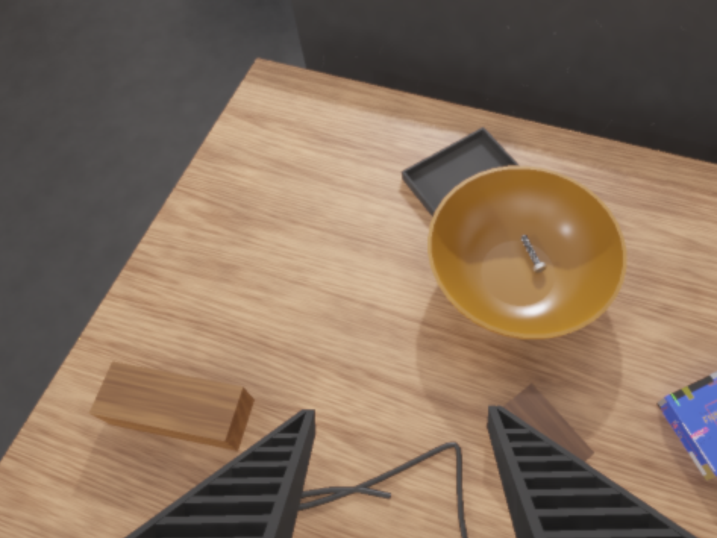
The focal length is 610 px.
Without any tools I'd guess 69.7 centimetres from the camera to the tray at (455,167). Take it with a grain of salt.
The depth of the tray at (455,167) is 57.2 centimetres.
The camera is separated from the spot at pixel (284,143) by 60.9 centimetres.
